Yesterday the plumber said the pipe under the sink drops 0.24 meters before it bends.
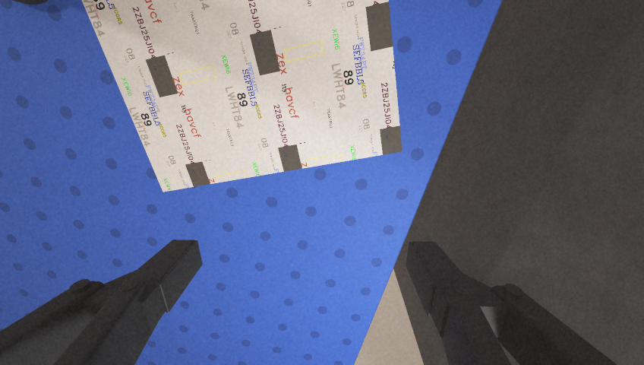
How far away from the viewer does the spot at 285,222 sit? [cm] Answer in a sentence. It's 32.4 cm away.
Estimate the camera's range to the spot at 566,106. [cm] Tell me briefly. About 46.8 cm from the camera.
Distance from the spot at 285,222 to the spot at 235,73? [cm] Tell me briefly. About 18.1 cm.
